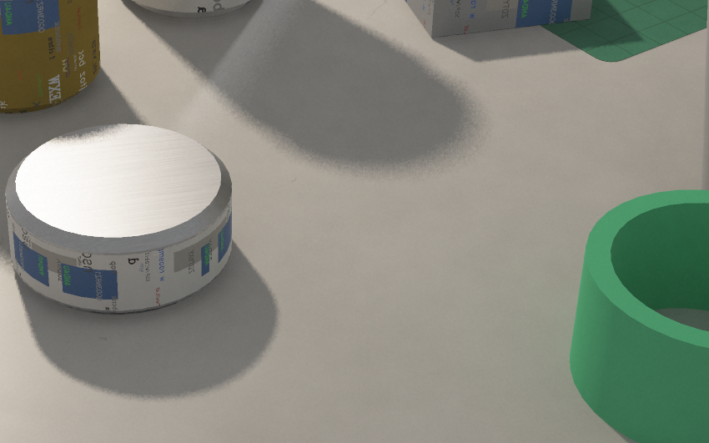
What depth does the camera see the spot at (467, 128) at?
Approx. 73.1 centimetres
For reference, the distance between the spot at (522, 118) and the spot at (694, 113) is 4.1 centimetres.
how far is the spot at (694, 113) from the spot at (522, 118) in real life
4.1 centimetres
